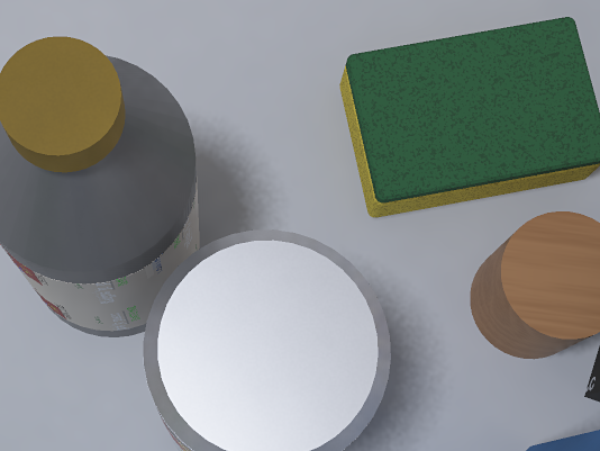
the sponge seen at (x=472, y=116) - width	60 mm
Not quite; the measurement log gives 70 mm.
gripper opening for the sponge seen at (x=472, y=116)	70 mm
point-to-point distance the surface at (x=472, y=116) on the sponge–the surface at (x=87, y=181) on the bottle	208 mm
